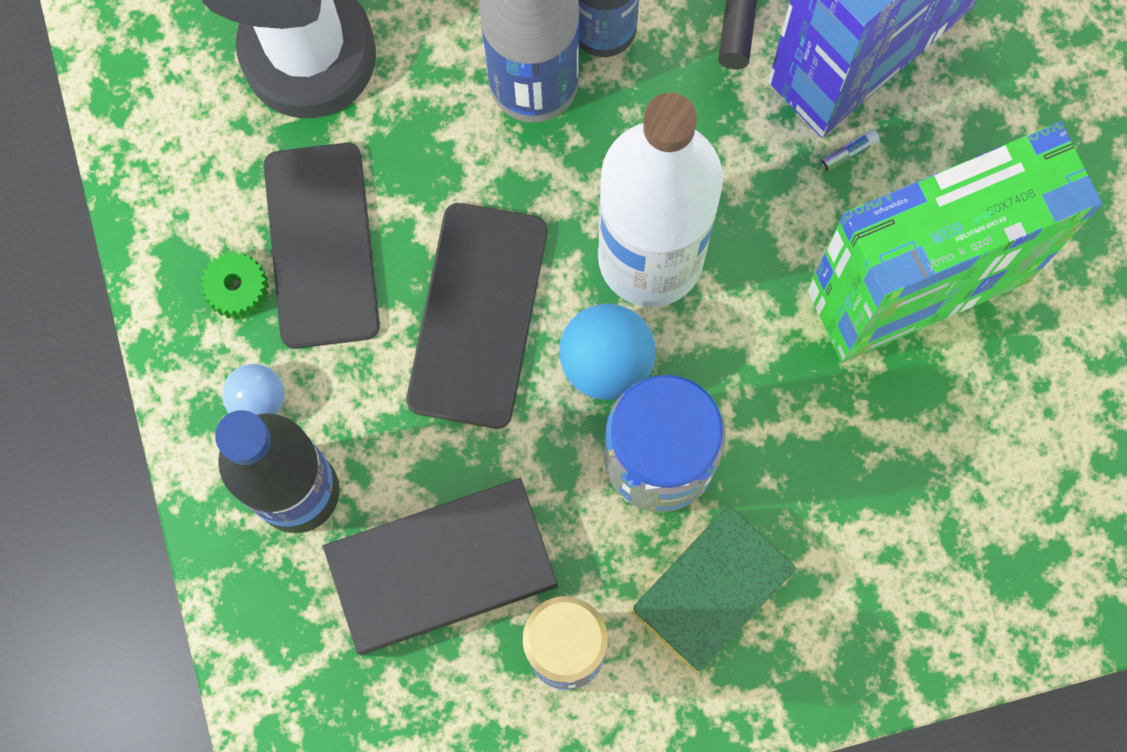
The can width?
Something like 2 inches.

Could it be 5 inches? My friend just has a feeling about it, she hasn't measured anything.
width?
2 inches or so.

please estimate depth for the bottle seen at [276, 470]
Looks like 47 inches.

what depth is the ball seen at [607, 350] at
Approximately 52 inches.

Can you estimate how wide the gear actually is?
Roughly 2 inches.

